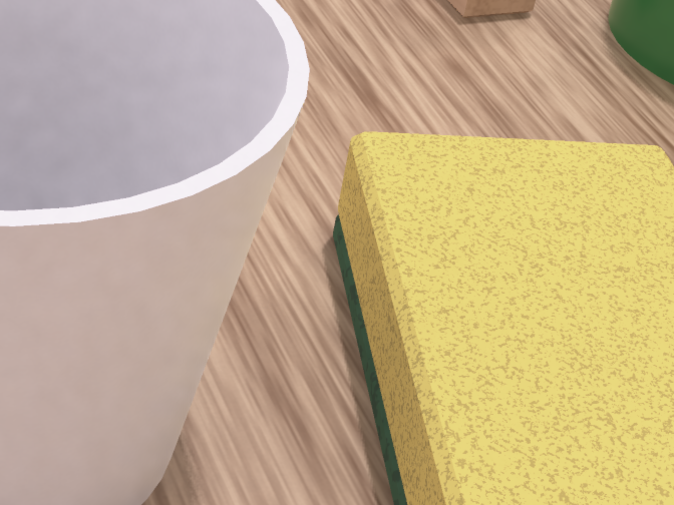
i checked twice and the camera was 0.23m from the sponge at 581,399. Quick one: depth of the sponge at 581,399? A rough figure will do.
0.23m
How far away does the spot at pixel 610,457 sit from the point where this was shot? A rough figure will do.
0.22m
